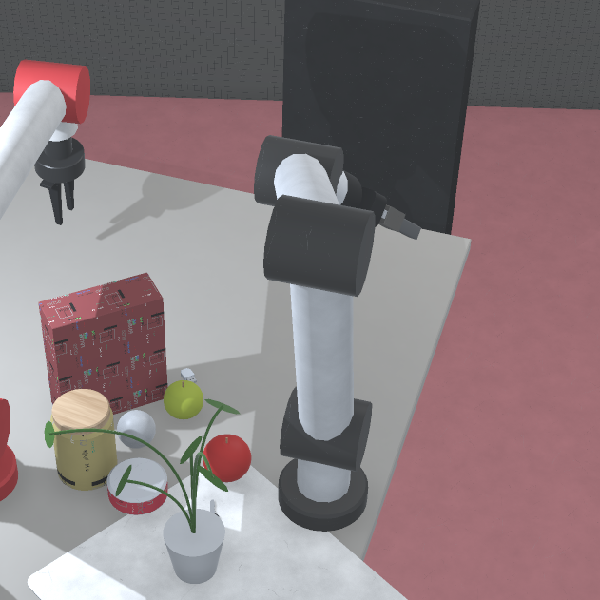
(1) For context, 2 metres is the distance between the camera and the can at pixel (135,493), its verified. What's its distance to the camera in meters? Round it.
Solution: 2
